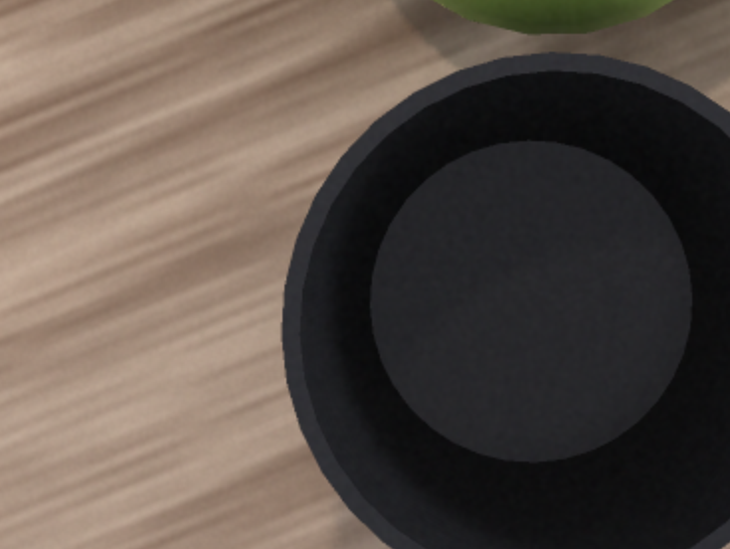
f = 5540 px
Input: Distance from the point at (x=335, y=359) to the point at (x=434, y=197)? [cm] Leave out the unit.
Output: 5.5
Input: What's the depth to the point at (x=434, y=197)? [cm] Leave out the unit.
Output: 97.4
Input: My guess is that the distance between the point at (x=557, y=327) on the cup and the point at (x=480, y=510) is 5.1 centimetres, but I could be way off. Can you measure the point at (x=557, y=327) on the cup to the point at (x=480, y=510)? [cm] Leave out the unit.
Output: 5
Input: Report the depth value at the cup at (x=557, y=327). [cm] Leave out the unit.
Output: 97.6
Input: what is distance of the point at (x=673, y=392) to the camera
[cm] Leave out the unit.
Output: 97.1
